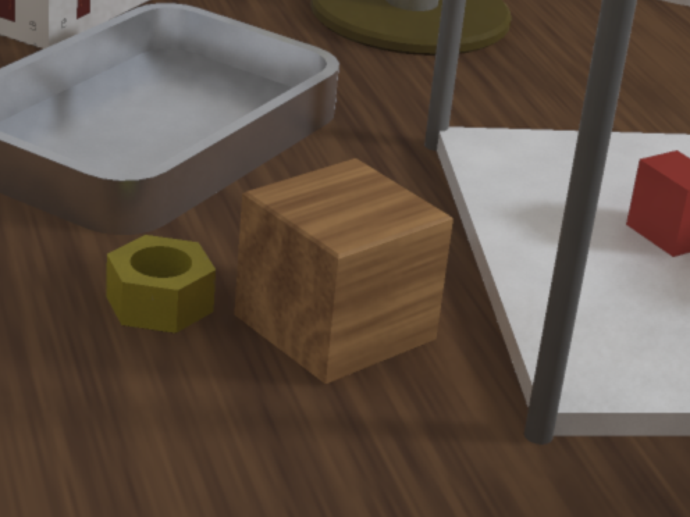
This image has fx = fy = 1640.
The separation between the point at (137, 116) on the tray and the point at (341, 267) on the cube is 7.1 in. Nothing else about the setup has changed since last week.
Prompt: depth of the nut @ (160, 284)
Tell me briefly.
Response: 19 in.

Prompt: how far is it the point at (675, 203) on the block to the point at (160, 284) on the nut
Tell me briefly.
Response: 6.8 in

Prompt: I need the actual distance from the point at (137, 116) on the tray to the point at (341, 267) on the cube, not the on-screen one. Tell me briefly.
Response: Straight line: 7.1 in.

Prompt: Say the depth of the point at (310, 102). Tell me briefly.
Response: 23.8 in from the camera.

